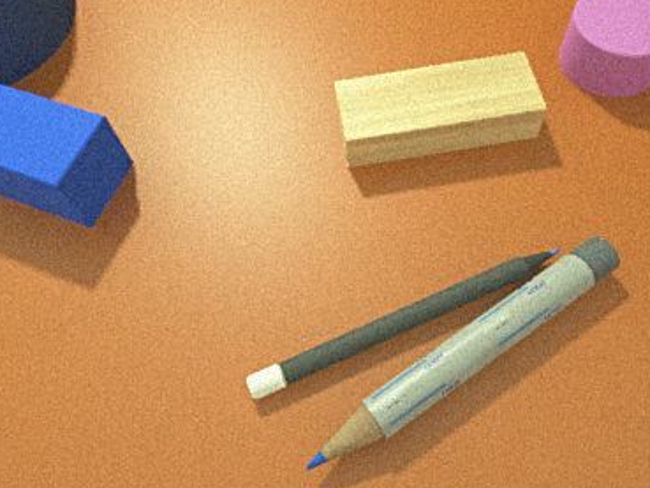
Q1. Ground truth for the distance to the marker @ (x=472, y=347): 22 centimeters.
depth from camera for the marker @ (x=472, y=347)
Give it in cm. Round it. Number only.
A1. 22

